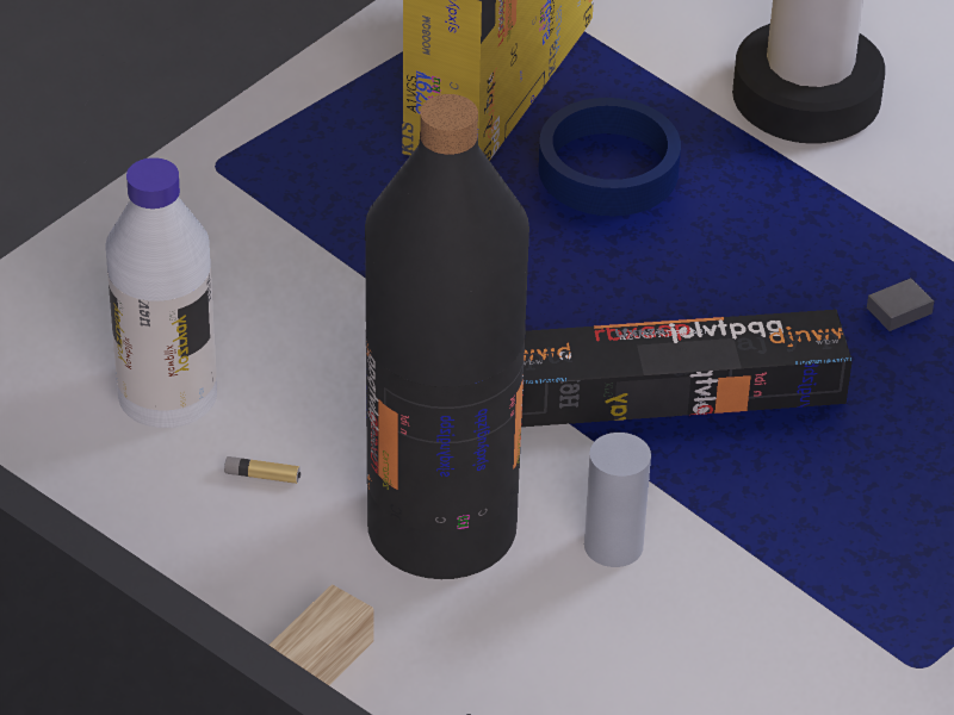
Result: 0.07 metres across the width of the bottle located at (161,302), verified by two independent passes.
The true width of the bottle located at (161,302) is 0.07 metres.
